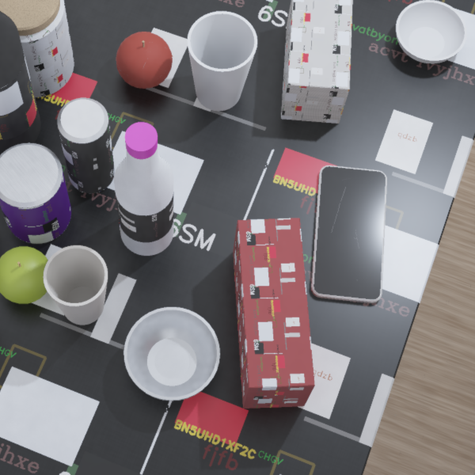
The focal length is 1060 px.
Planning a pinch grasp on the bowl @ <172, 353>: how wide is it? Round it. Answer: approx. 0.1 m
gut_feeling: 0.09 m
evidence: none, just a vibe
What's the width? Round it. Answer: approx. 0.1 m
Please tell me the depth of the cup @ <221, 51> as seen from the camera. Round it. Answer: approx. 1.22 m
